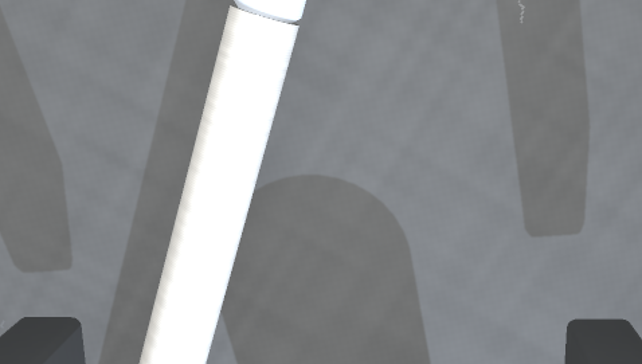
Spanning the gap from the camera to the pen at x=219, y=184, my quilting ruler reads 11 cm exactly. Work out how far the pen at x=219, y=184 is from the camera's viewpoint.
11 cm
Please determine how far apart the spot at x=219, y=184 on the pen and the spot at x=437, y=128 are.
4 cm
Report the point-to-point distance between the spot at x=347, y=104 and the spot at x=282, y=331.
4.6 cm
